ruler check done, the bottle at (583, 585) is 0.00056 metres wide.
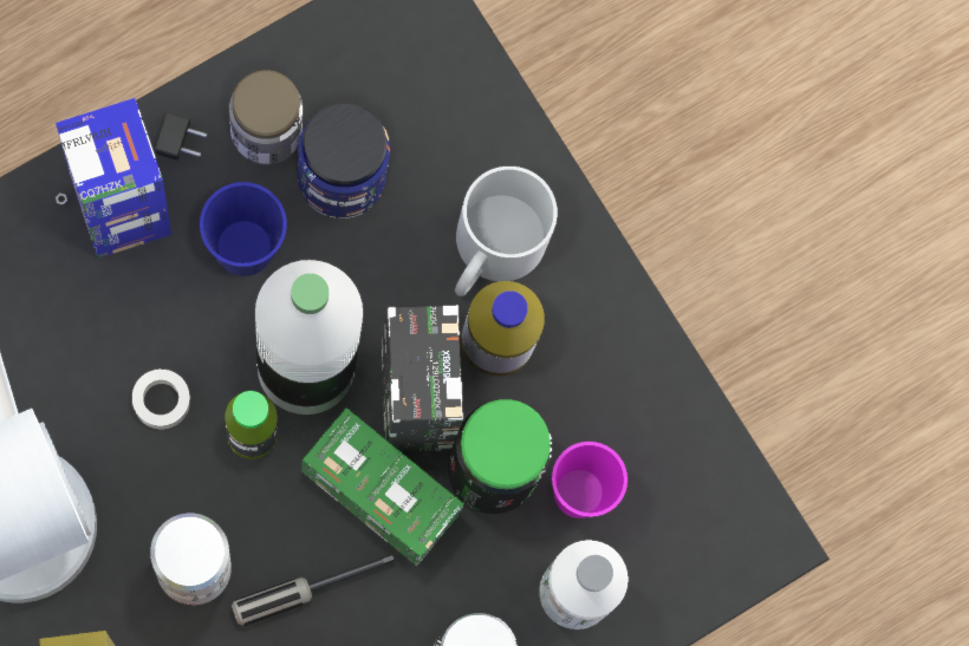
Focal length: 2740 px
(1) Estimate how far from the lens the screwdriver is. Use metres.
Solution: 2.4 metres
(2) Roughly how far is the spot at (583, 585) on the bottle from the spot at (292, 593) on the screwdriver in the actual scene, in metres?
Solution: 0.27 metres
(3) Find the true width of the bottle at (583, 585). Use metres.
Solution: Roughly 0.06 metres. The 0.00056 metres figure must have the wrong number or unit.
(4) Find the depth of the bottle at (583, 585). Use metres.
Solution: 2.28 metres
